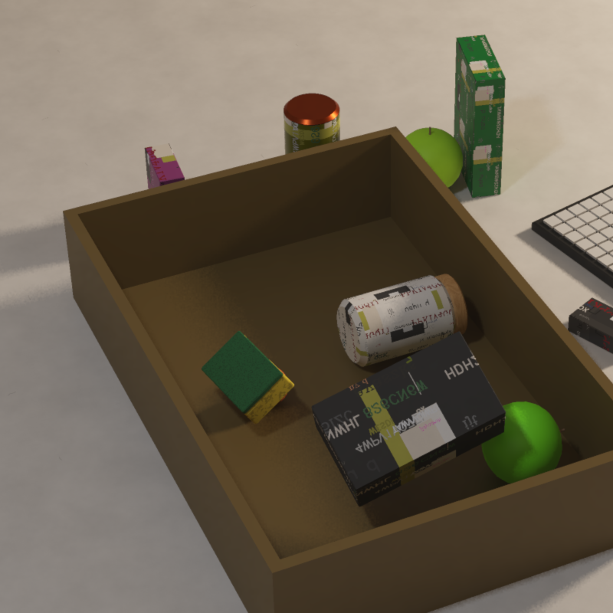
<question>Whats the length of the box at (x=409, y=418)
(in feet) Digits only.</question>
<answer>0.5</answer>
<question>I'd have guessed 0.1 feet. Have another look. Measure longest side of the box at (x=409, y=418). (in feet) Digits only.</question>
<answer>0.5</answer>
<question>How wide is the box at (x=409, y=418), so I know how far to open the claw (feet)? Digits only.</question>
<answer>0.4</answer>
